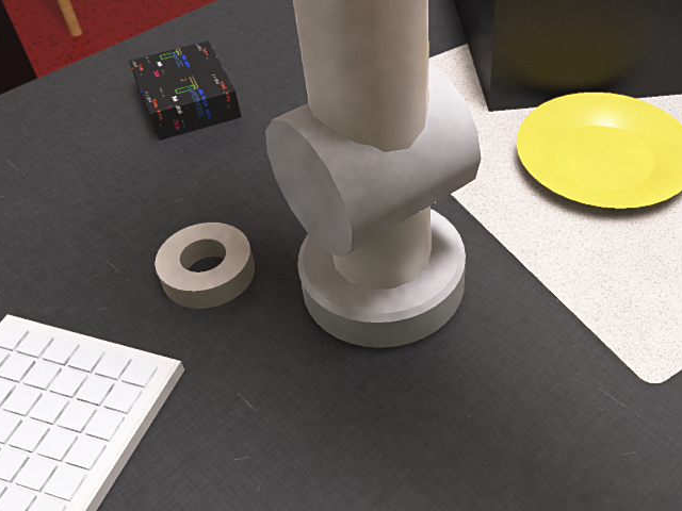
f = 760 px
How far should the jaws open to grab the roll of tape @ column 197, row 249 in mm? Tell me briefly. I'd say 63mm.
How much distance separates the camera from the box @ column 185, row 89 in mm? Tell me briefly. Roughly 649mm.
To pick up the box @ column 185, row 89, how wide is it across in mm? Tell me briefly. I'd say 72mm.
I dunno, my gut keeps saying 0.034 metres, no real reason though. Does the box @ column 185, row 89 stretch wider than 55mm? yes
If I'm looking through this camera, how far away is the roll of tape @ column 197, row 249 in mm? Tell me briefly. The camera is 549mm from the roll of tape @ column 197, row 249.
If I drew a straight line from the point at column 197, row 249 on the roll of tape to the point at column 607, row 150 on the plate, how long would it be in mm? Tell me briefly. 335mm or so.
